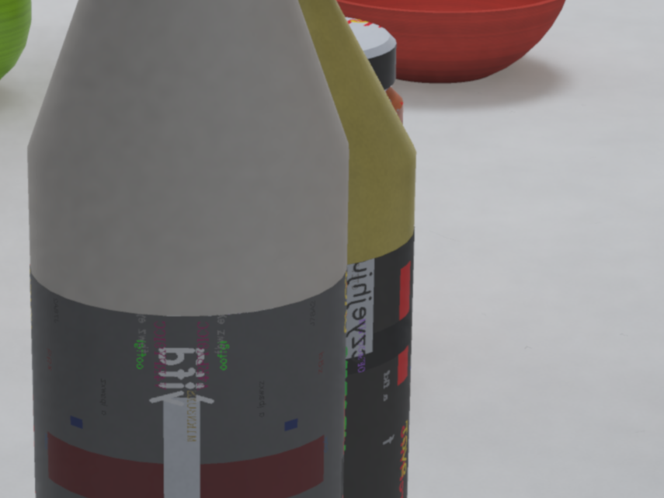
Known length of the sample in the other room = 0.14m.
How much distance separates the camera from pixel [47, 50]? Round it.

I'd say 1.11m.

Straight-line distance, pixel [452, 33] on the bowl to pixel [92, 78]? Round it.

About 0.6m apart.

